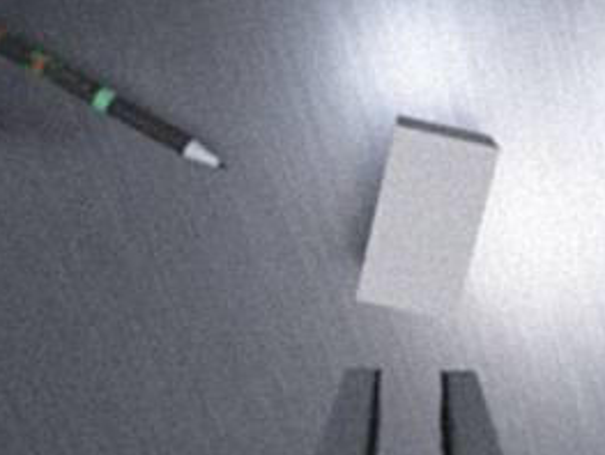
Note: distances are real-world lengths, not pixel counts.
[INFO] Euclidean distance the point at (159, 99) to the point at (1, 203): 6.9 centimeters.
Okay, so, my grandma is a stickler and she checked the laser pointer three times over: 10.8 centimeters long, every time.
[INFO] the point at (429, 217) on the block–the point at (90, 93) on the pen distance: 11.5 centimeters.
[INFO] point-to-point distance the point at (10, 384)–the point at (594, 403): 21.9 centimeters.
